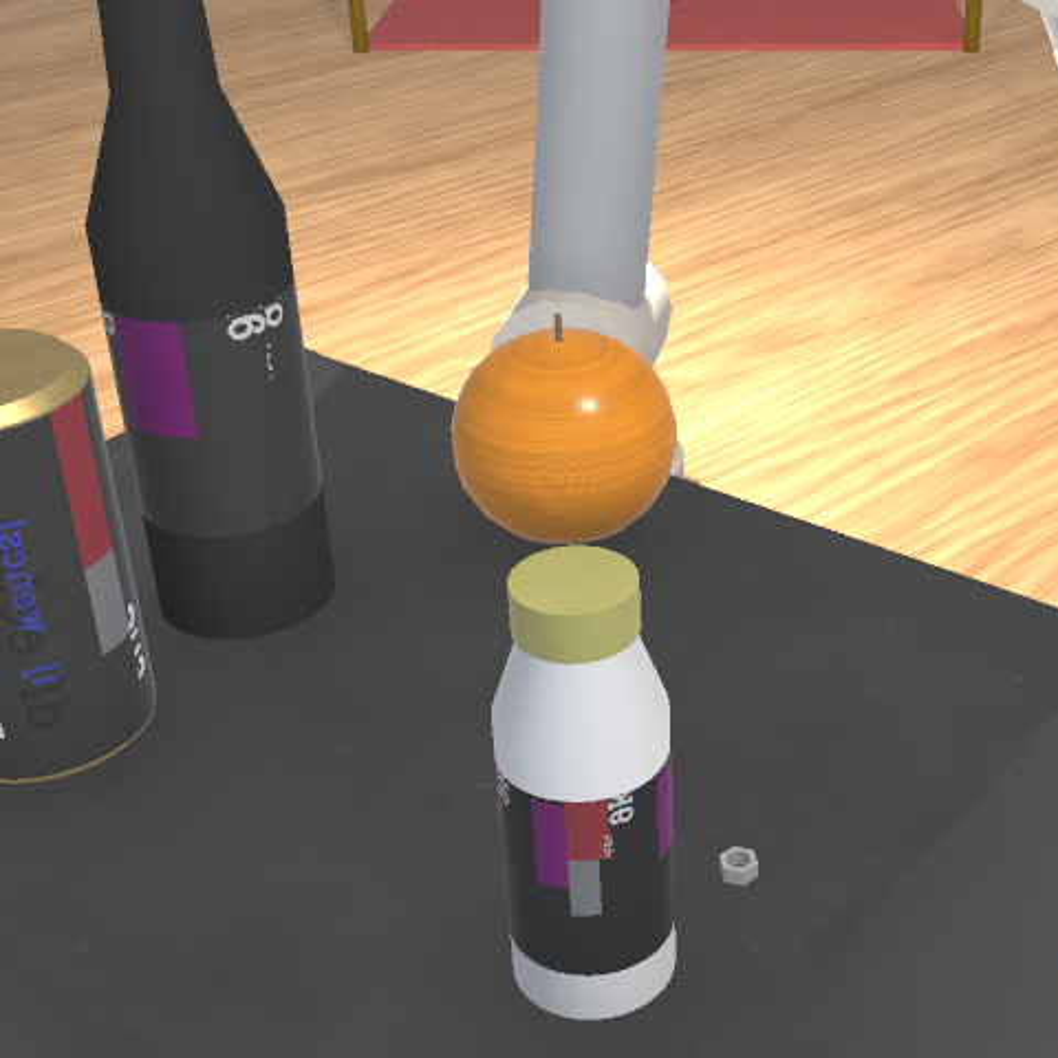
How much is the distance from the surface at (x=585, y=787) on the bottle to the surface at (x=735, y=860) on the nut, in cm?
The segment joining the surface at (x=585, y=787) on the bottle and the surface at (x=735, y=860) on the nut has a length of 9.8 cm.

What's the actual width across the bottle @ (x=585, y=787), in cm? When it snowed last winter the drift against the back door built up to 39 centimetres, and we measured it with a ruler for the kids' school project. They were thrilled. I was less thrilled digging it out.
The bottle @ (x=585, y=787) measures 4.1 cm across.

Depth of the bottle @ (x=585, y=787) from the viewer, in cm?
The bottle @ (x=585, y=787) has a depth from the camera of 40.7 cm.

